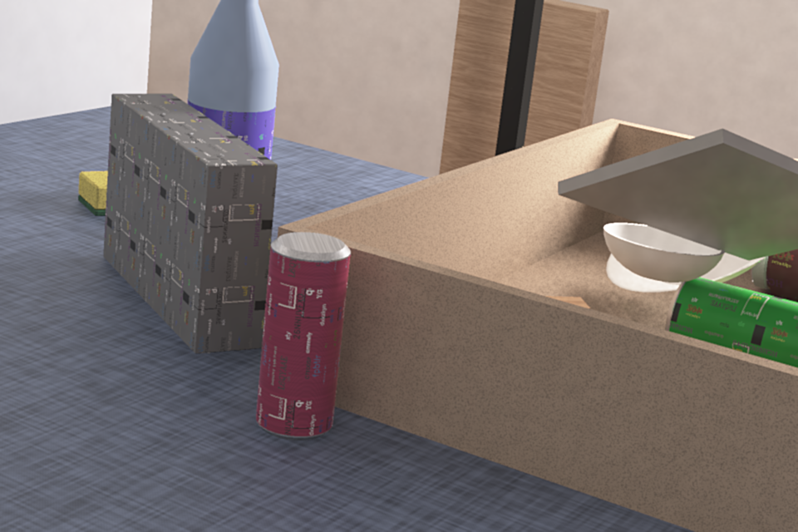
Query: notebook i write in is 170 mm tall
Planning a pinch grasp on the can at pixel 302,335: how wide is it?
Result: roughly 52 mm
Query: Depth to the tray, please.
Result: Approximately 1111 mm.
